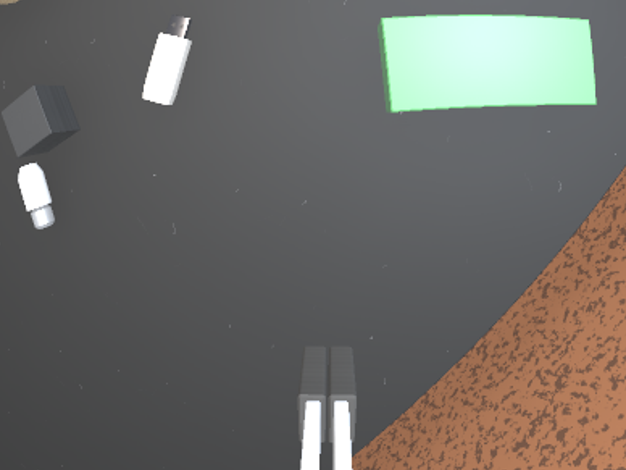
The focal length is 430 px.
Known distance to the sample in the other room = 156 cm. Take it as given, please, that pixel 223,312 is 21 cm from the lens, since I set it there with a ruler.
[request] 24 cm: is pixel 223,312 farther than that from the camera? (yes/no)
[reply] no
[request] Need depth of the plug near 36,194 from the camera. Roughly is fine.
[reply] ~19 cm
